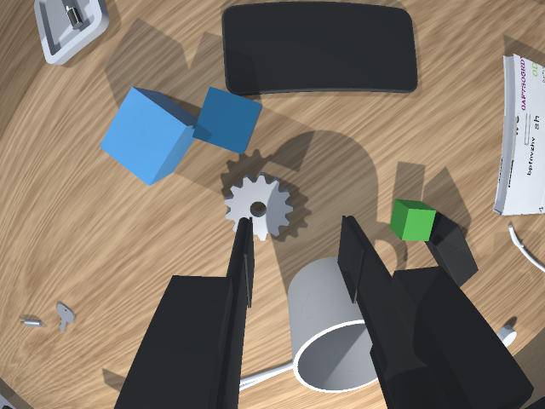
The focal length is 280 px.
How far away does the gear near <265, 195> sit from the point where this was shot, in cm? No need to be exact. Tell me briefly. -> Roughly 20 cm.
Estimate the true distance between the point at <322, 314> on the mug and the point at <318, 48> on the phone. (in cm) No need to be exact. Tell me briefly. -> Looks like 19 cm.
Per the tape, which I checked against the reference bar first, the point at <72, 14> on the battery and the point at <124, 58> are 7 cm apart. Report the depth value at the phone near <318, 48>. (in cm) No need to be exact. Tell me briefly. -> Depth: 17 cm.
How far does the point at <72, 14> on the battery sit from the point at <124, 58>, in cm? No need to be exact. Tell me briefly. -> 7 cm
